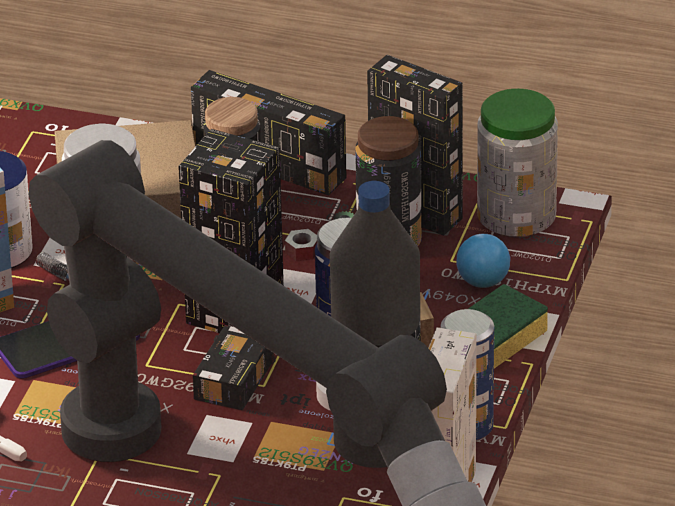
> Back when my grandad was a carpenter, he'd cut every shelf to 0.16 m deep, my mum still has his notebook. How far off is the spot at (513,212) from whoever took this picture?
4.52 m.
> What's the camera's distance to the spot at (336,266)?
4.12 m.
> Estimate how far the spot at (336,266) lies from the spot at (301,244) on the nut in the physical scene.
0.4 m.
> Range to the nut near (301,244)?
4.51 m.
